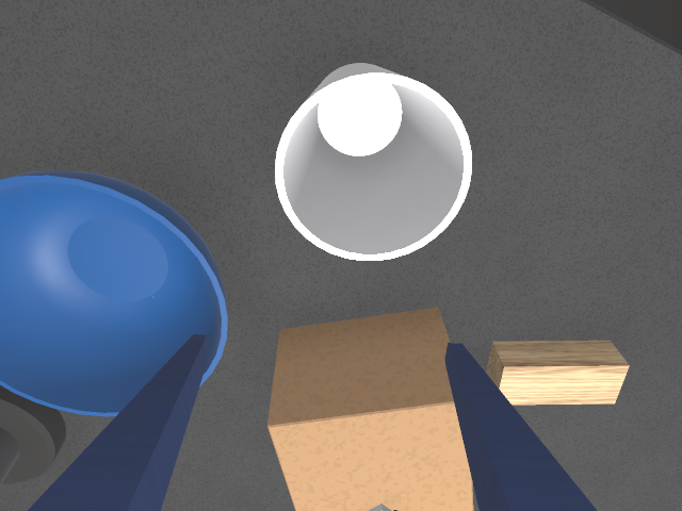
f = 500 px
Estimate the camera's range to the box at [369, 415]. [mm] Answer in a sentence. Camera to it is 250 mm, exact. The camera depth at the box at [369, 415] is 250 mm.
